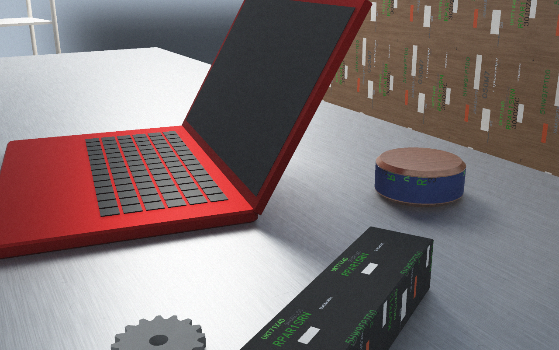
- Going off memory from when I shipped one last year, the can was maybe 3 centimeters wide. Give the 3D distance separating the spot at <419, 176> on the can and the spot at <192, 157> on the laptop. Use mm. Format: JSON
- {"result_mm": 255}
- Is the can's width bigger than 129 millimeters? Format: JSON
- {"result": false}
